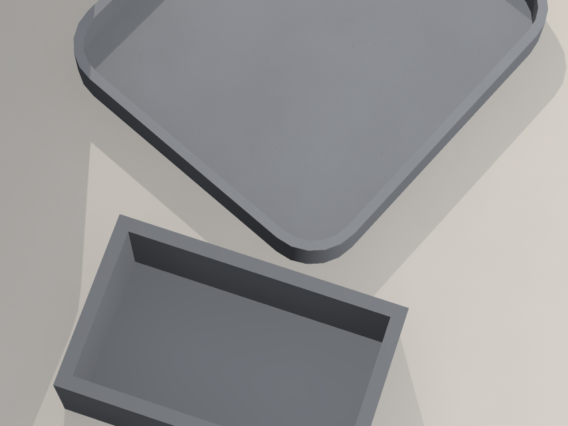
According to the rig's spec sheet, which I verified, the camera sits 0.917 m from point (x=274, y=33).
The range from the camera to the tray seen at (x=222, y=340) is 0.86 m.
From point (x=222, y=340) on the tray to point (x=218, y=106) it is 0.13 m.
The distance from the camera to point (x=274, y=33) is 0.917 m.
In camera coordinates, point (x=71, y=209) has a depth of 0.885 m.
